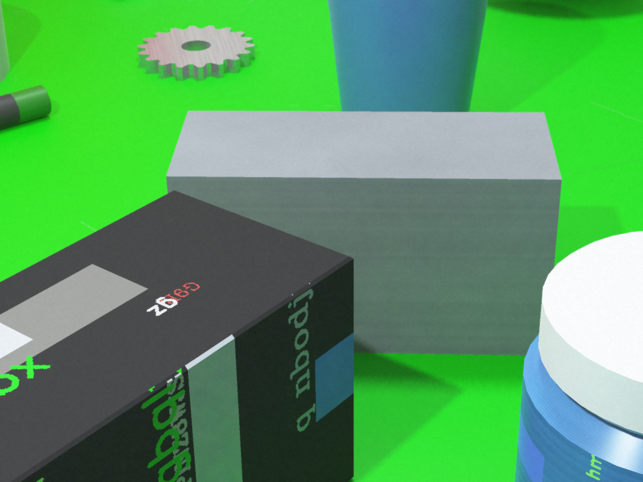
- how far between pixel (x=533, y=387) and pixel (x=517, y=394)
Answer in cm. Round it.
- Approx. 15 centimetres.
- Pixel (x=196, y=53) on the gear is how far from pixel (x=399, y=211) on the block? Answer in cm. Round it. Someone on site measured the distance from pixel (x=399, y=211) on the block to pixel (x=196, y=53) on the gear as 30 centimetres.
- 30 centimetres.
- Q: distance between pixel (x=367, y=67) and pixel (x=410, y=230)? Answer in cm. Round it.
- Approx. 16 centimetres.
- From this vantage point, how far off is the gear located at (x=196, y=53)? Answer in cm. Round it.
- Approx. 70 centimetres.
